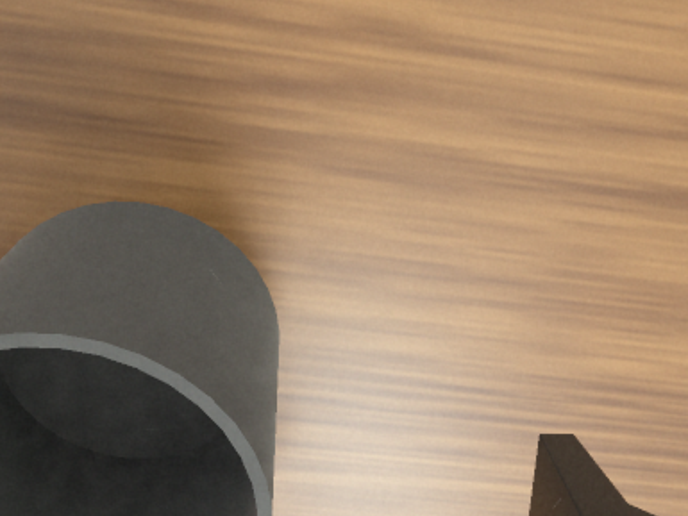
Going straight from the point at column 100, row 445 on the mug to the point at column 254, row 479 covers 0.101 m.
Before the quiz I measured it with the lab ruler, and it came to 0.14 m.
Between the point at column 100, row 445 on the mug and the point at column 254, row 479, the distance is 0.14 m.
